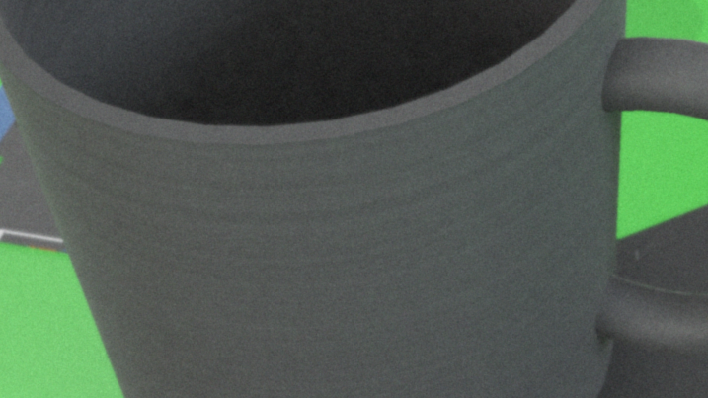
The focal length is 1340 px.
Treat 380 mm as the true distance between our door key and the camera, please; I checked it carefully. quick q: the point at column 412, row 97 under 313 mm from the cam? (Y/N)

Y

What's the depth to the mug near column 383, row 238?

166 mm

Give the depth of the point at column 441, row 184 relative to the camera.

163 mm

